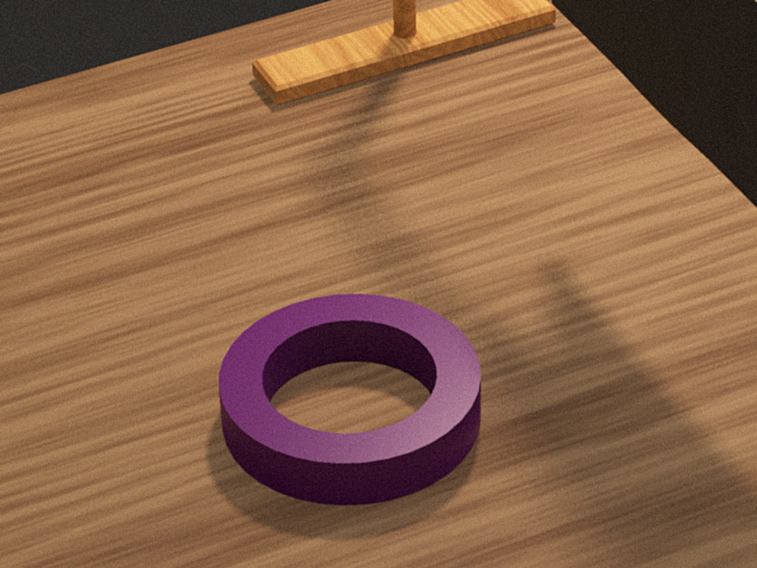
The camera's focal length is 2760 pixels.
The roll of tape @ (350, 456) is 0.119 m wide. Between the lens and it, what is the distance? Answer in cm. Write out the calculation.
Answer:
Real size ≈ 11.9 cm (your figure)
Edge pixels: (220, 399), (480, 399)
Size in the image = 480 - 220 = 260 px
Distance from the camera = focal length * real size / size in the image = 2760 * 11.9 / 260 = 126.3 cm
